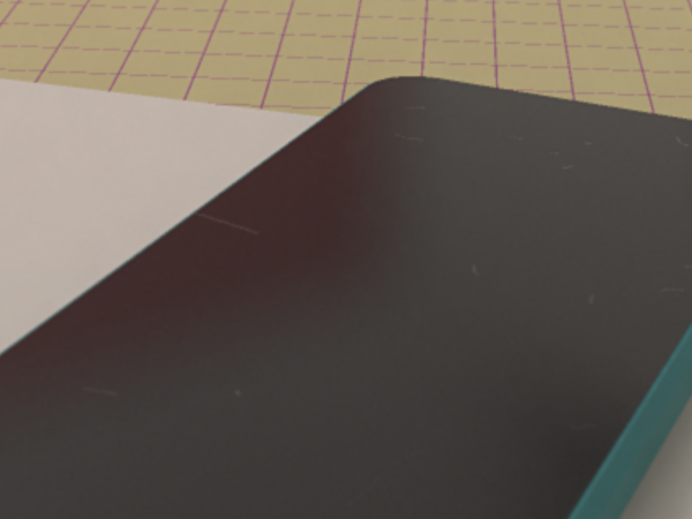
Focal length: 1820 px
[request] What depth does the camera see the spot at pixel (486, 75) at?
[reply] 31.6 centimeters
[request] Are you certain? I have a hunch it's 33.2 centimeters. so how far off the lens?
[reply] 31.6 centimeters
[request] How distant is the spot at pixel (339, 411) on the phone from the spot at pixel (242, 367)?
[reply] 1.4 centimeters
